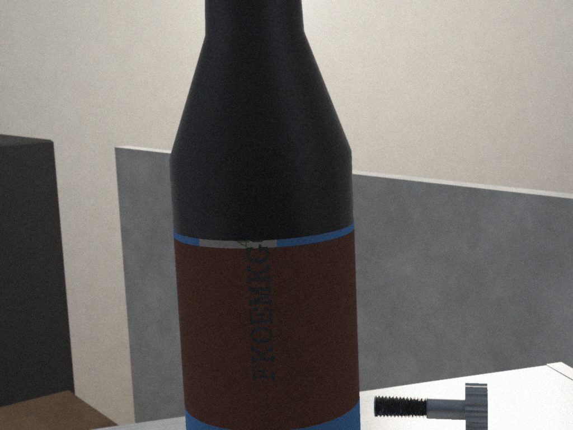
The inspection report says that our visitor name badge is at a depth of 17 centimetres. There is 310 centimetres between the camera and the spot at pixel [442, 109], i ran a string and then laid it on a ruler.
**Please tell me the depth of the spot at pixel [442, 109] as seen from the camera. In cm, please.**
310 centimetres.

